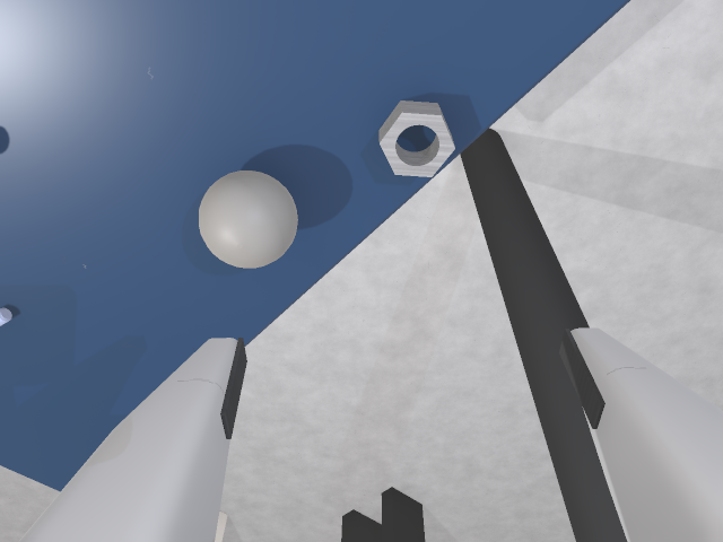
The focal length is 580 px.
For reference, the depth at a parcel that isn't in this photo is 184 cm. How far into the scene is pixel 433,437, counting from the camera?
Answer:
About 175 cm
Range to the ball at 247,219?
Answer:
About 21.6 cm
